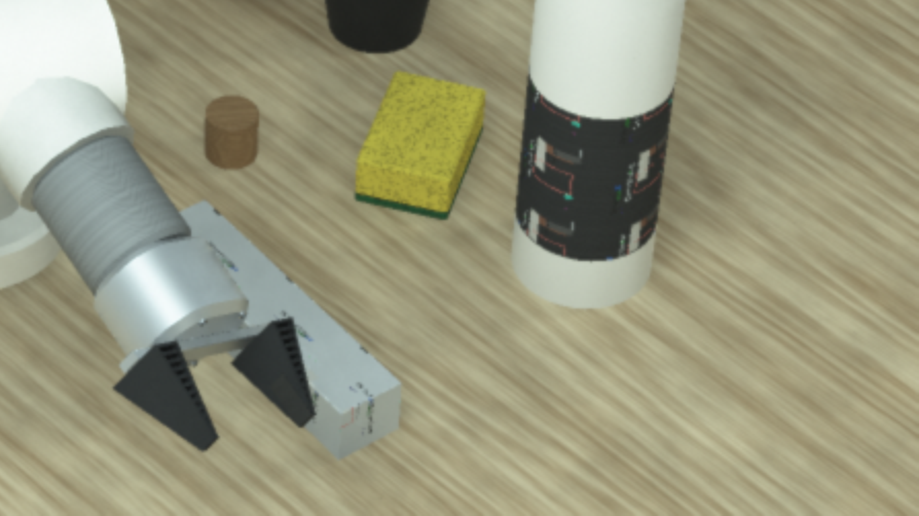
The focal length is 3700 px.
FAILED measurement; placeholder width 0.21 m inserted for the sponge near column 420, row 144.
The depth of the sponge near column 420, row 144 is 2.35 m.
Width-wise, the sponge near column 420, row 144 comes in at 0.07 m.
